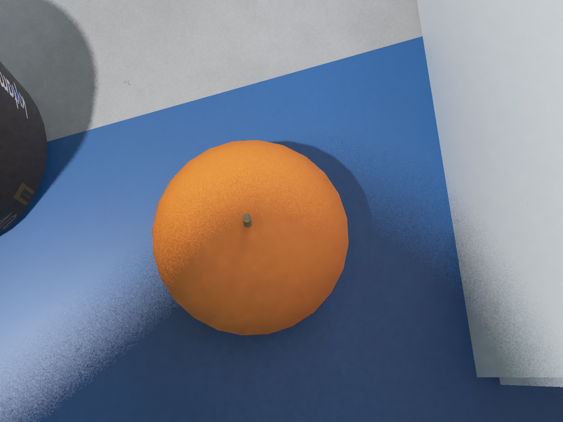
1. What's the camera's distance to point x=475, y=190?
about 30.1 cm
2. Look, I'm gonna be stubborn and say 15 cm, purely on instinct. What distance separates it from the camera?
about 30.1 cm
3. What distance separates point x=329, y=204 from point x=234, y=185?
about 3 cm
